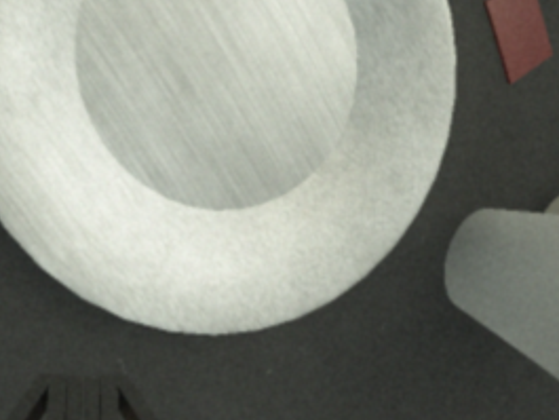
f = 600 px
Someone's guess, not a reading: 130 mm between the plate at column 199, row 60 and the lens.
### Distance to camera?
~229 mm

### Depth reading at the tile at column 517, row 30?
~318 mm

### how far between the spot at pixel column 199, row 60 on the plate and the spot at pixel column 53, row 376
~166 mm

